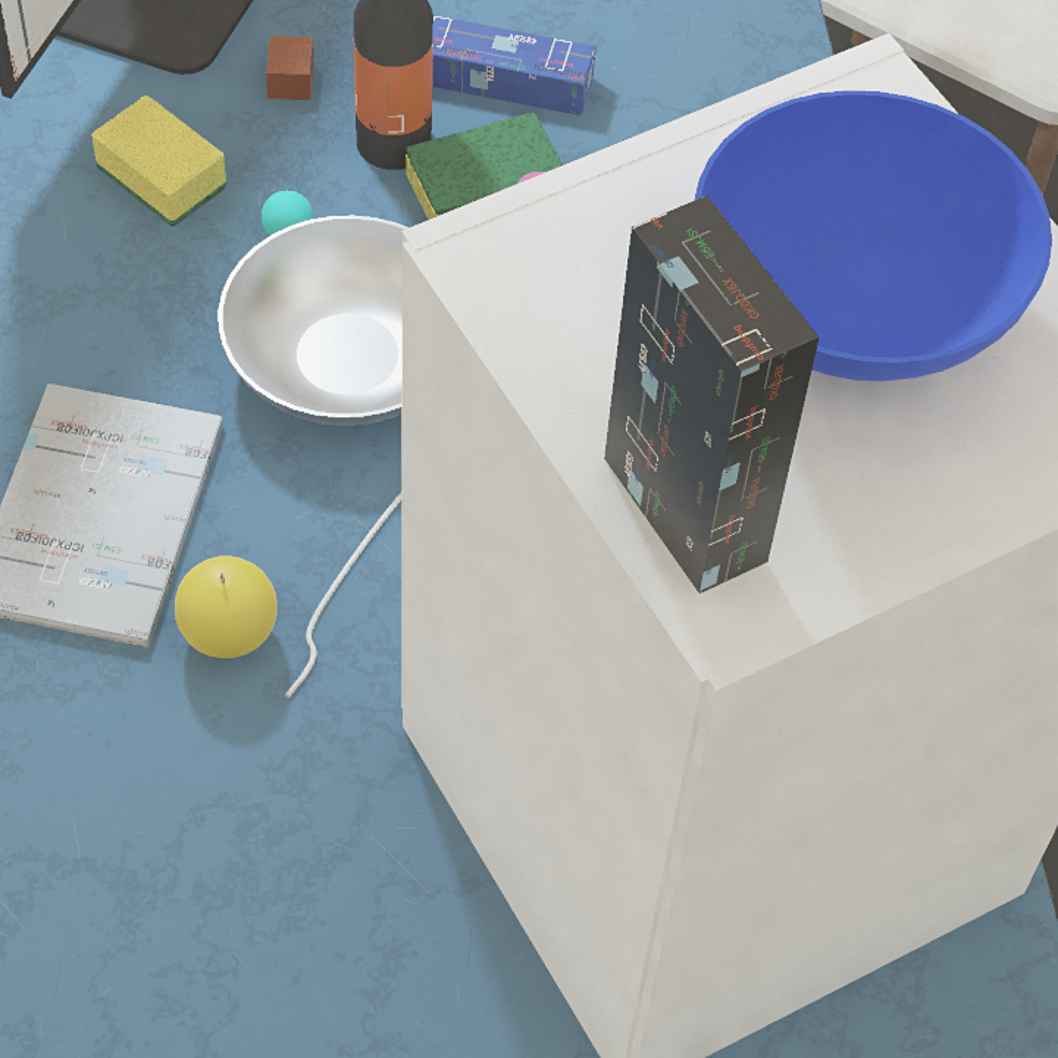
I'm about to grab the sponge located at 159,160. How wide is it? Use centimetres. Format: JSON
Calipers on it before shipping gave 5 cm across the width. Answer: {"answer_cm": 5}
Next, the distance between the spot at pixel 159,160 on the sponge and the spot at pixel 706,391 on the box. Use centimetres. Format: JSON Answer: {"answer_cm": 69.2}
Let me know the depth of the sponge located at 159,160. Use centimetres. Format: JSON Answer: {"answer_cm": 138.7}
